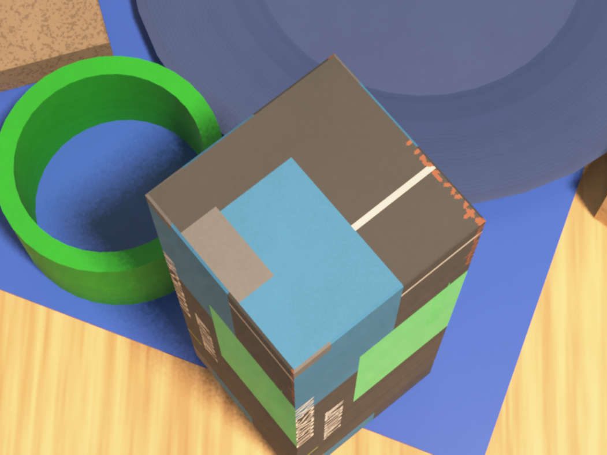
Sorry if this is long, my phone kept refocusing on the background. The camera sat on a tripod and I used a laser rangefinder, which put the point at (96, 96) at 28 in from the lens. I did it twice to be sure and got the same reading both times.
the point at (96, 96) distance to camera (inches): 28
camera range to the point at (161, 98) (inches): 28
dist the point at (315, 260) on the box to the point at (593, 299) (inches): 11
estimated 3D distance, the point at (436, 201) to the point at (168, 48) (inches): 12
